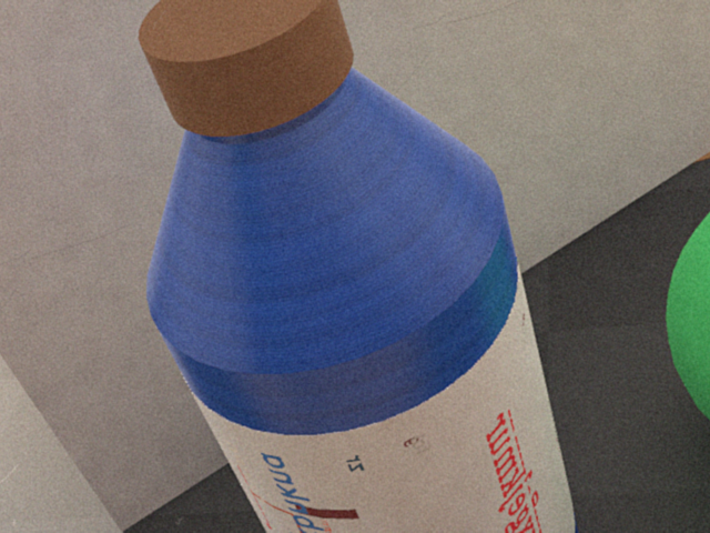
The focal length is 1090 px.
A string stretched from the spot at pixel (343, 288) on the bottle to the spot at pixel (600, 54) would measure 0.16m.
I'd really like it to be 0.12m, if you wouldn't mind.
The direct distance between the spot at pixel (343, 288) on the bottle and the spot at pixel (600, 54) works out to 0.16m.
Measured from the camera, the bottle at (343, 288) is 0.16m away.
